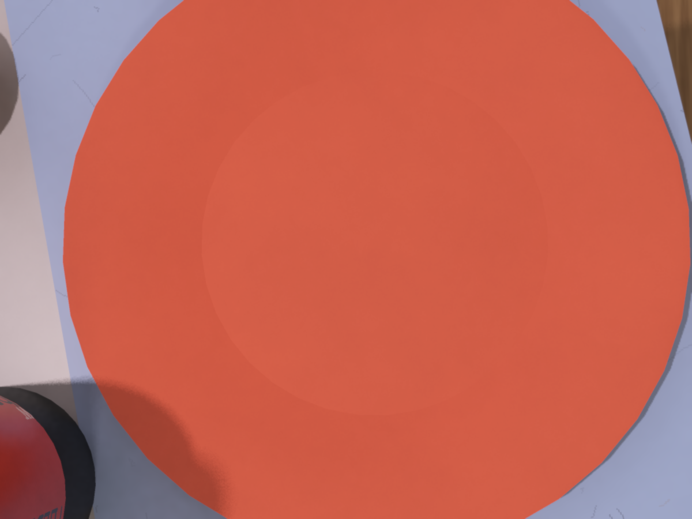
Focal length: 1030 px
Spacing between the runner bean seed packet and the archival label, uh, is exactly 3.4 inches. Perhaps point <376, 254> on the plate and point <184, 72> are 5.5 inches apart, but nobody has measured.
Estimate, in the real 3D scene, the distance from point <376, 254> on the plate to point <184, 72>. ~4.1 inches
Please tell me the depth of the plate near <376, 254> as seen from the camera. ~16 inches
